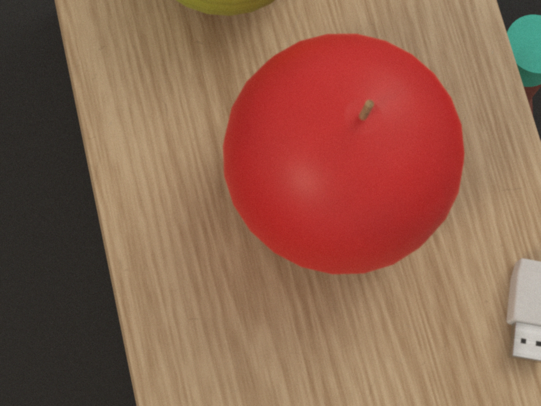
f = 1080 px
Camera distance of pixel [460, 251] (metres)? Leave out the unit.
0.384
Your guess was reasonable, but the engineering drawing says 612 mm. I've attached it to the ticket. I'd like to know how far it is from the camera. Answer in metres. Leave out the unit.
0.612
